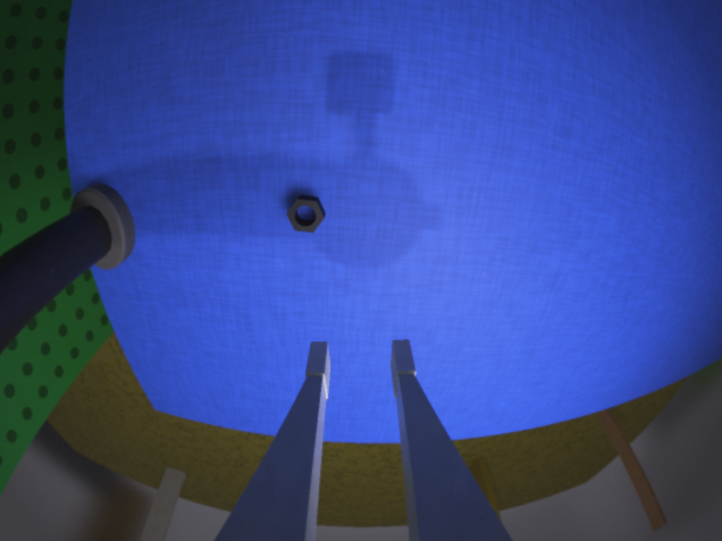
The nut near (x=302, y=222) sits 231 millimeters from the camera.
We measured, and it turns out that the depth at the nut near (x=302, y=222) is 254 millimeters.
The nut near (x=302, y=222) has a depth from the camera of 254 millimeters.
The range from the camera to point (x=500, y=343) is 341 millimeters.
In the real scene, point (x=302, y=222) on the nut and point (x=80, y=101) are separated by 298 millimeters, point to point.
